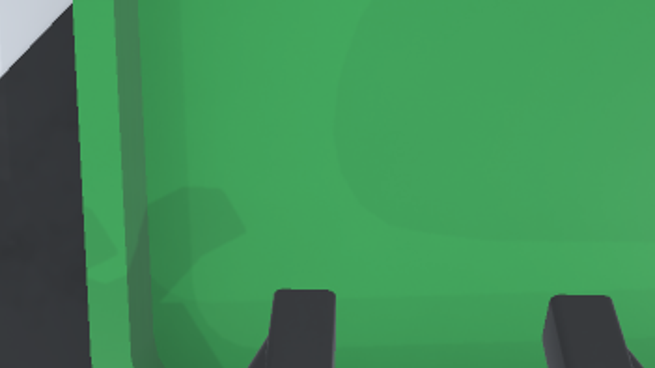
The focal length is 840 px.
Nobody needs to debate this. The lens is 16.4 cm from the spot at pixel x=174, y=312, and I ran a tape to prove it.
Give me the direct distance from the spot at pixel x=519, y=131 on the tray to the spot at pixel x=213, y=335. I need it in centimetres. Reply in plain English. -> A straight line from the spot at pixel x=519, y=131 on the tray to the spot at pixel x=213, y=335 would be 7.1 cm long.
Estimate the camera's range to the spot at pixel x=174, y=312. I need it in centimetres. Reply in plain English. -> Along the camera's viewing axis, the spot at pixel x=174, y=312 is 16.4 cm out.
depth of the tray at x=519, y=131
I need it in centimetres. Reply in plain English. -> The tray at x=519, y=131 has a depth from the camera of 16 cm.
